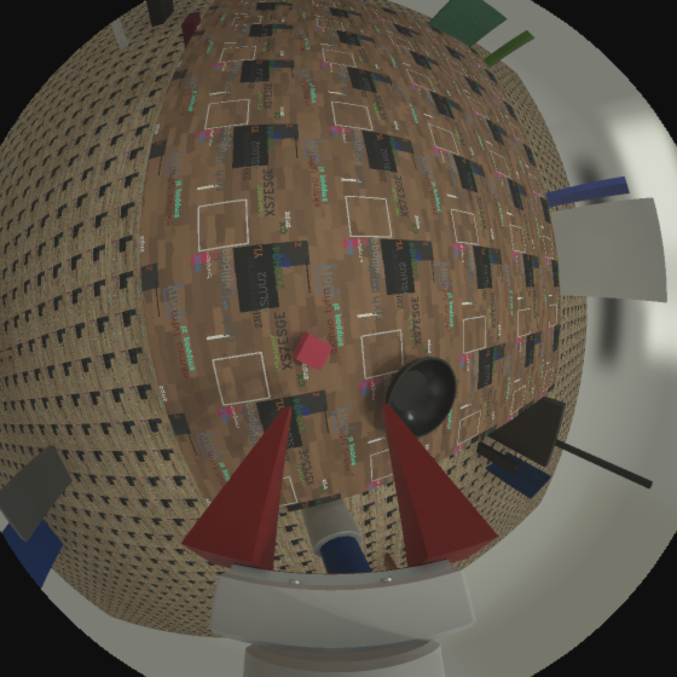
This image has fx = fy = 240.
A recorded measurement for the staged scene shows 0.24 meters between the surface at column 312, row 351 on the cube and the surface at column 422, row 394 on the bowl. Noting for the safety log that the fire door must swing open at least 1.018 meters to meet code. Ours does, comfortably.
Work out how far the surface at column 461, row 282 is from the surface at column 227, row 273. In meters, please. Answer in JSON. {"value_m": 0.424}
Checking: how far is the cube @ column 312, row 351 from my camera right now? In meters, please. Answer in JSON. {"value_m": 0.324}
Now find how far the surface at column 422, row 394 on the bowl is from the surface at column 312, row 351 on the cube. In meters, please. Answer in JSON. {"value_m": 0.24}
